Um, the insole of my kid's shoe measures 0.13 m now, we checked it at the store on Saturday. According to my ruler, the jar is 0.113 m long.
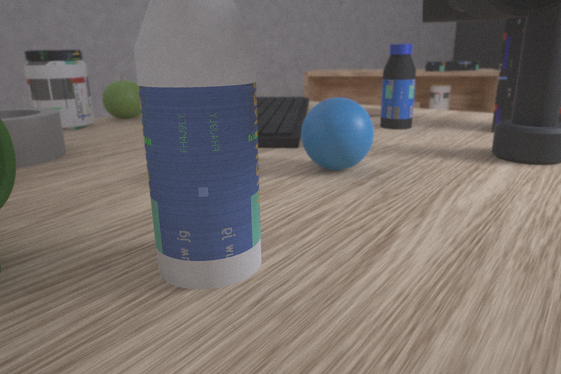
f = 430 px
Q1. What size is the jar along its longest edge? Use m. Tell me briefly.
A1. That's given as 0.113 m.

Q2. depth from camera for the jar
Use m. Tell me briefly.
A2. 0.616 m from the camera.

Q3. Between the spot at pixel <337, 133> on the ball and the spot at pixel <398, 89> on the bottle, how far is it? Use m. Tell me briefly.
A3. It comes to 0.266 m.

